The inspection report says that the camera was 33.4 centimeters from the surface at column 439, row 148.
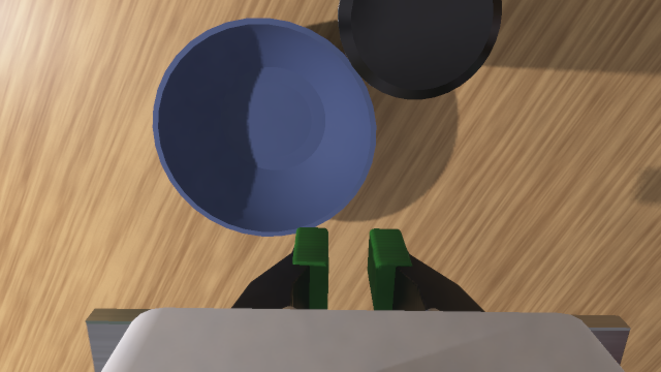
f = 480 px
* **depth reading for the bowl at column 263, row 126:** 32.6 centimeters
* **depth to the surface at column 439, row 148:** 33.4 centimeters
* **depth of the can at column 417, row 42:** 16.9 centimeters
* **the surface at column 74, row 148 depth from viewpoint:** 33.7 centimeters
